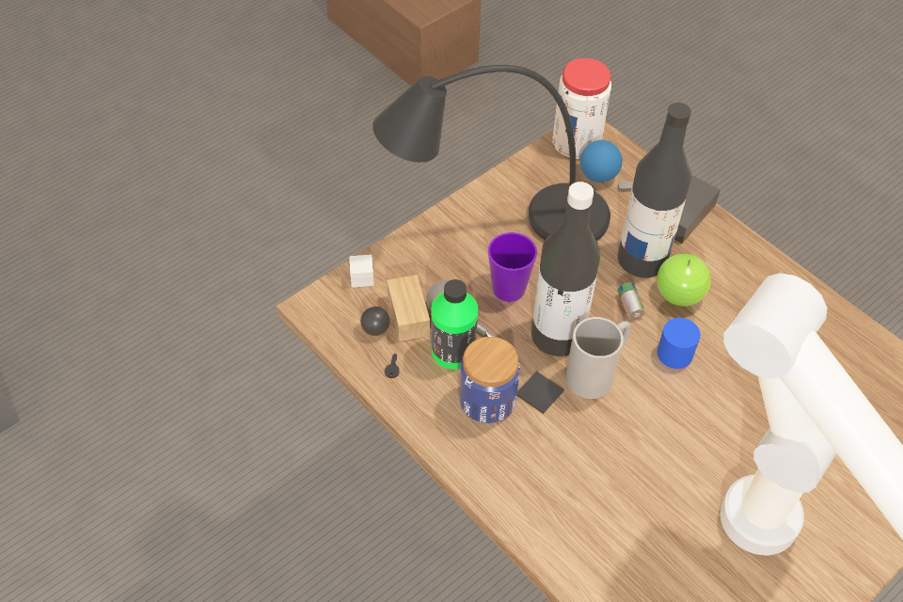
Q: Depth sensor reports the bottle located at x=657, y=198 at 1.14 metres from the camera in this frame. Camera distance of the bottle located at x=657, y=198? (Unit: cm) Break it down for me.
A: Distance = 114.0 cm, as given
No estimate is needed, so the answer is 114.0 cm.
